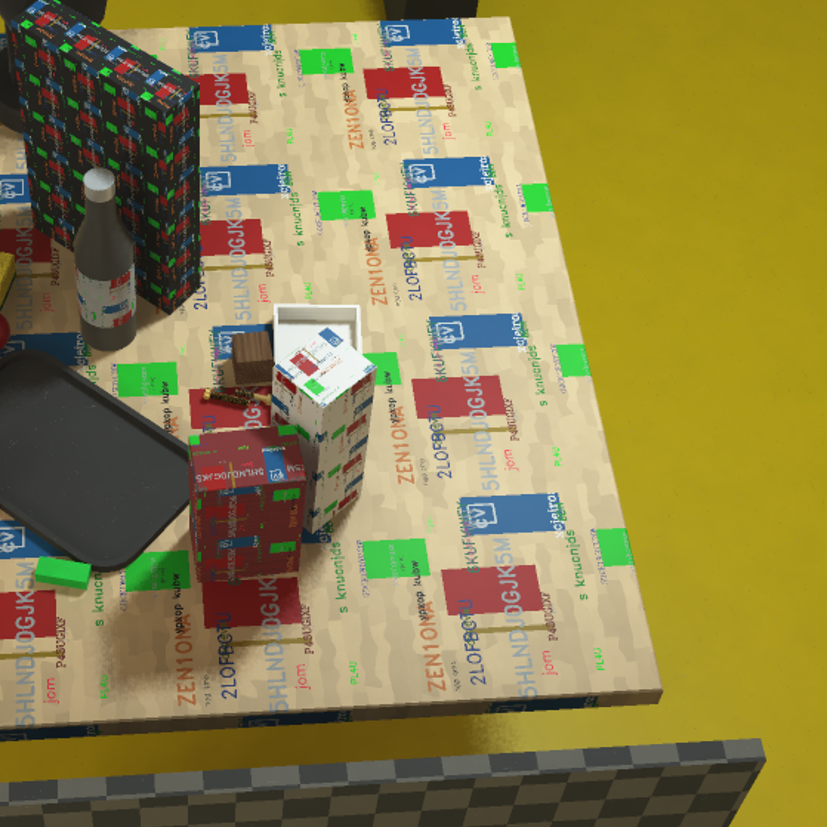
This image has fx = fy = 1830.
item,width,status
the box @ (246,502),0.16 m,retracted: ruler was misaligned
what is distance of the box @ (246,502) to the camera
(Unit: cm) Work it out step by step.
Physical size ≈ 10.4 cm
Edges: (190, 509), (303, 497)
Size in the image = √((303 - 190)² + (509 - 497)²) = 114 px
Depth = focal length × physical size / size in the image = 1830 × 10.4 / 114 = 166.9 cm
